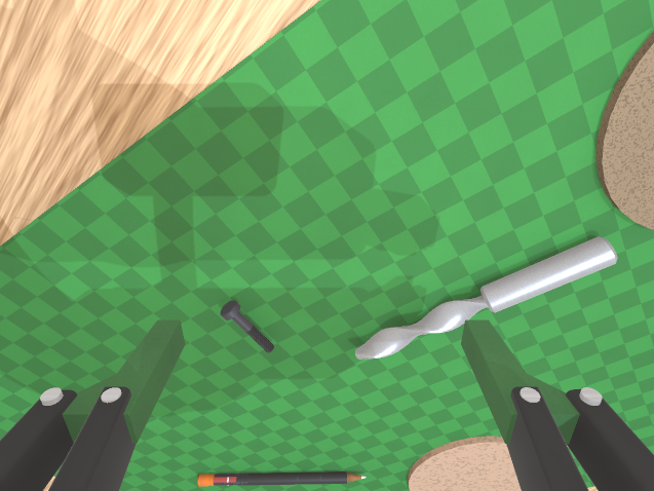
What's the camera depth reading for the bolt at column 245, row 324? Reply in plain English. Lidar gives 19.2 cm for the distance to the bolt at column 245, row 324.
The bolt at column 245, row 324 has a depth from the camera of 19.2 cm.

